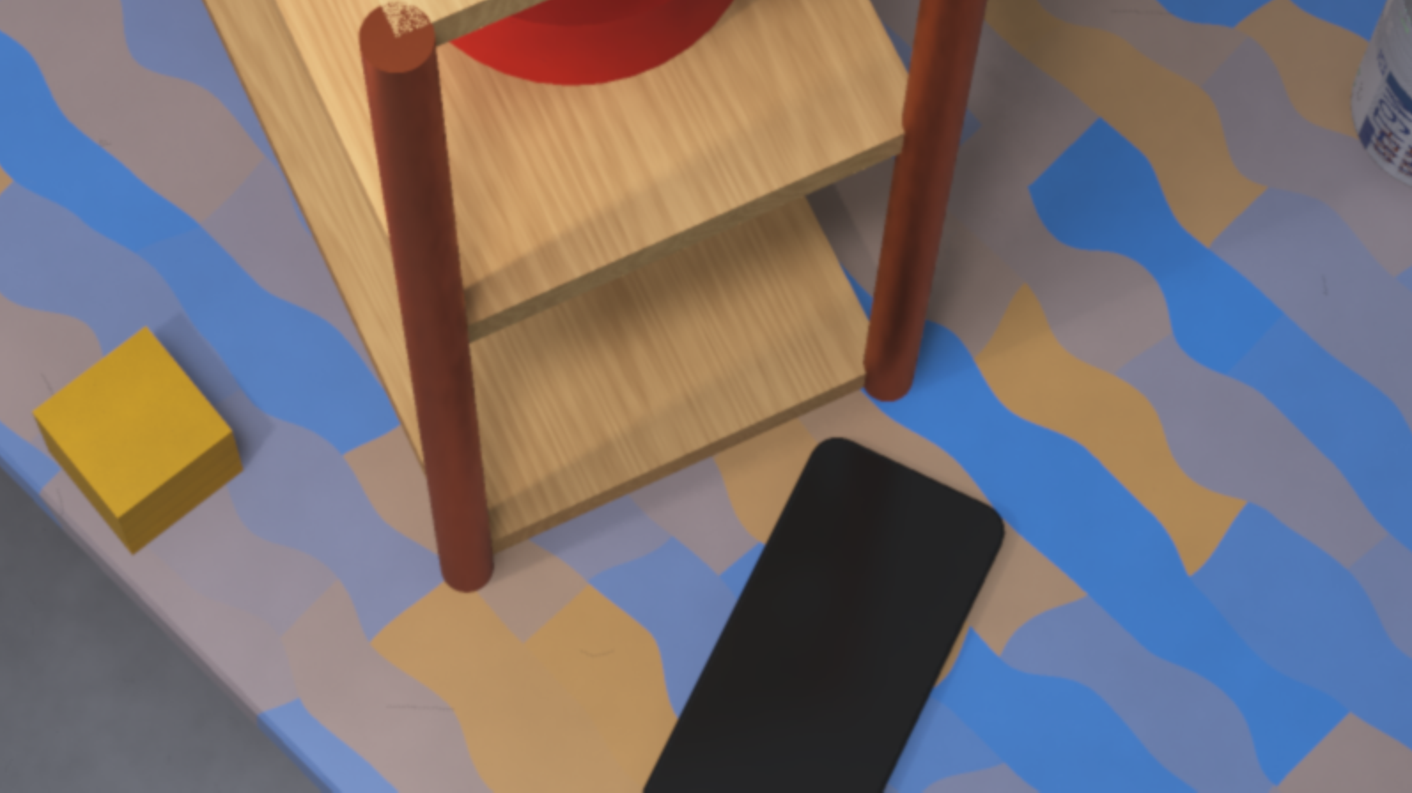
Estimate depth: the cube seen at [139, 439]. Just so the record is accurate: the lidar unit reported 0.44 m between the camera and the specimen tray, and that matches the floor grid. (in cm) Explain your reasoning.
True size ≈ 5.1 cm
Edges: (78, 486), (200, 393)
Size in the image = sqrt((200 - 78)^2 + (486 - 393)^2) = 153 px
Focal length ≈ 4490 px
Distance = focal length * true size / size in the image = 4490 * 5.1 / 153 = 149.7 cm
